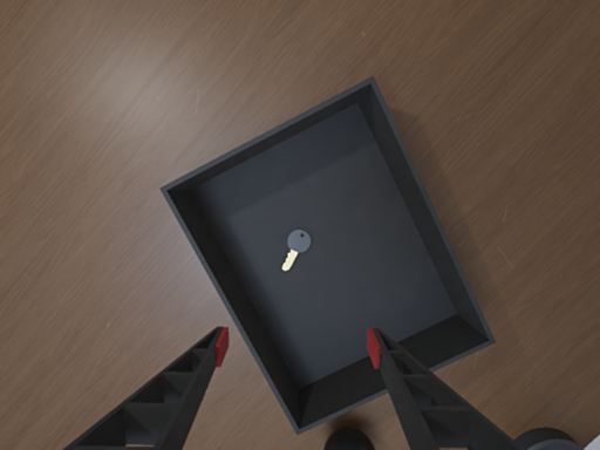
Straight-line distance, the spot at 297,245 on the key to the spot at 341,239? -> 4.6 centimetres.
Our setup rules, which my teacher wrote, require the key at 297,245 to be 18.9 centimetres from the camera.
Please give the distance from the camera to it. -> 33 centimetres.
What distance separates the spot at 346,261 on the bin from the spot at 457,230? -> 12 centimetres.
